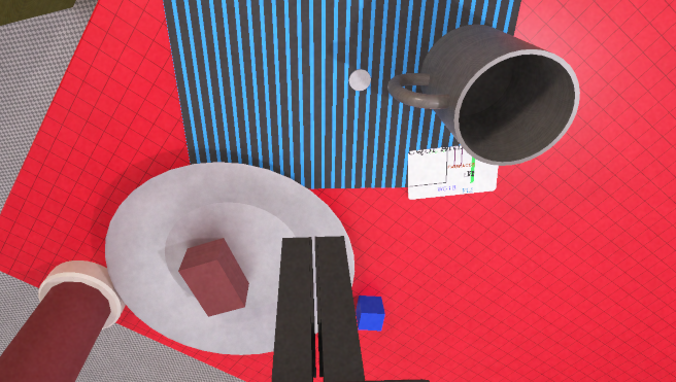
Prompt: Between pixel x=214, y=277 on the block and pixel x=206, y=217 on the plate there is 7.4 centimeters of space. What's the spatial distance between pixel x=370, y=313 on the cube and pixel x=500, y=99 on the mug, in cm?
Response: In the real scene, pixel x=370, y=313 on the cube and pixel x=500, y=99 on the mug are separated by 31.8 centimeters, point to point.

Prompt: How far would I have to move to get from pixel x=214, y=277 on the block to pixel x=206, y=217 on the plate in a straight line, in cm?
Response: The distance from pixel x=214, y=277 on the block to pixel x=206, y=217 on the plate is 7.4 centimeters.

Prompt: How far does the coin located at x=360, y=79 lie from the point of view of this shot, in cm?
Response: Along the camera's viewing axis, the coin located at x=360, y=79 is 44 centimeters out.

